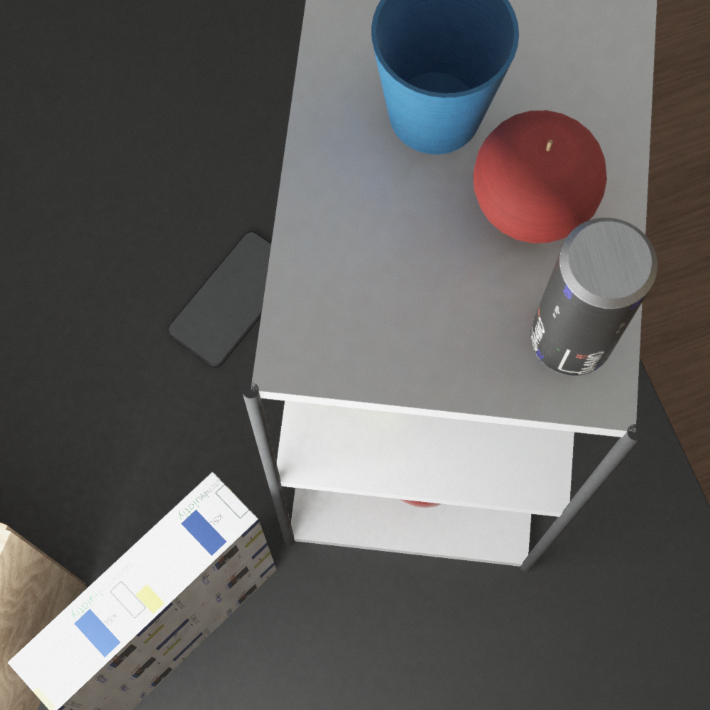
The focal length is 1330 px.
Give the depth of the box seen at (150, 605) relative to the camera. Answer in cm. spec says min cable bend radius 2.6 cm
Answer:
Roughly 106 cm.
